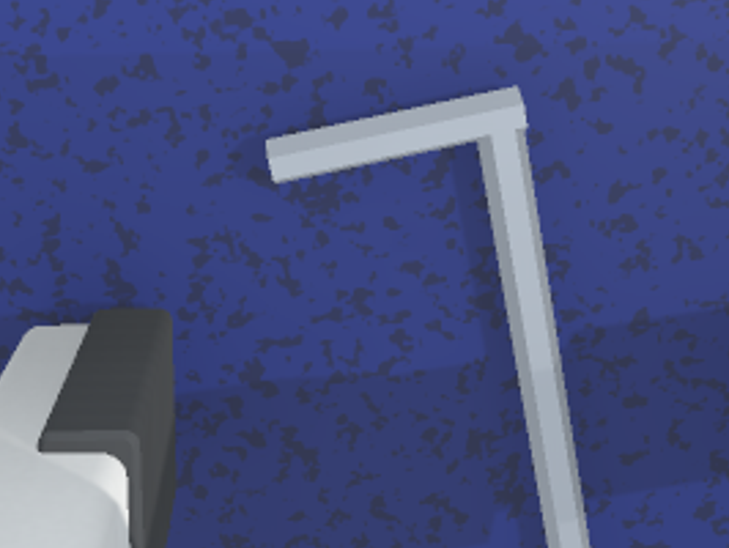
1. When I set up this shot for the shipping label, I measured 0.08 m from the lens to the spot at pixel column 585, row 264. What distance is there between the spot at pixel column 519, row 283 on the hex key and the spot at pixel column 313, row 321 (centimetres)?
1.5
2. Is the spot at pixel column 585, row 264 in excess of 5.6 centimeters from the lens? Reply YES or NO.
YES
